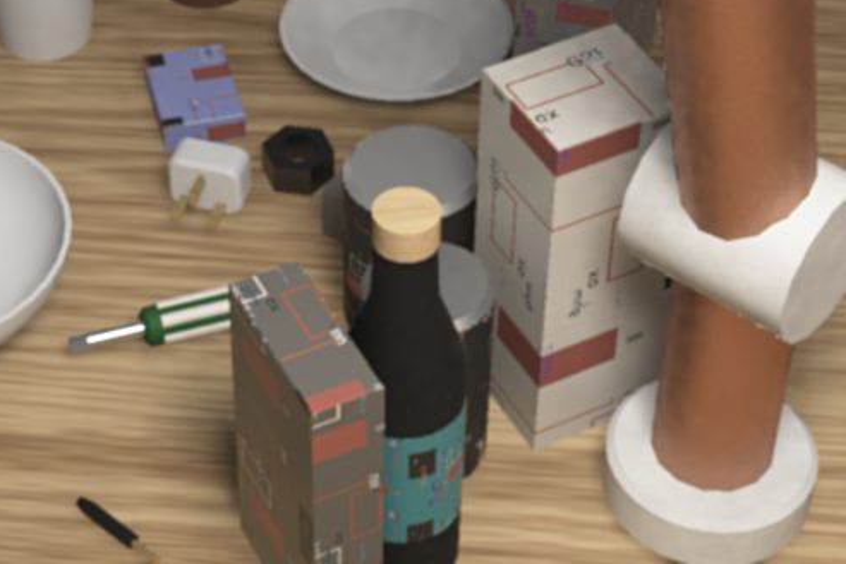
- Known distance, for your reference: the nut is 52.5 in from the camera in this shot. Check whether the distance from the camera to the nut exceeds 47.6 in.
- yes
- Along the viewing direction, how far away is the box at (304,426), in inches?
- 38.1 in.
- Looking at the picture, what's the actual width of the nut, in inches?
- 1.6 in
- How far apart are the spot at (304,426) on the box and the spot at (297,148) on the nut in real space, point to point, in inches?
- 15.1 in
